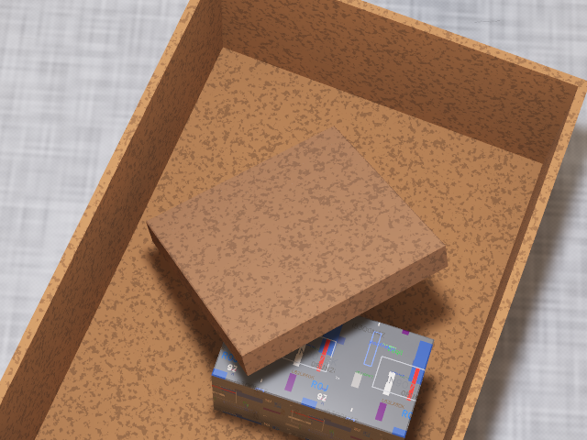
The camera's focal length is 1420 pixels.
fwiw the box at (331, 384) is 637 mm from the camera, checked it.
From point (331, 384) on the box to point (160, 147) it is 158 mm.
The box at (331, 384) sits 637 mm from the camera.
